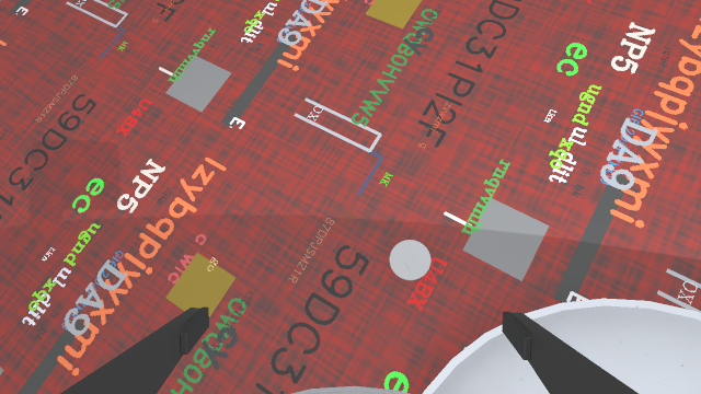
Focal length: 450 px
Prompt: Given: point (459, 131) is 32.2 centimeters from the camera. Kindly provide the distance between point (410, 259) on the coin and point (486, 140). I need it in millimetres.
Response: 102

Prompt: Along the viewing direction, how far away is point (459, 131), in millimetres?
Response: 322

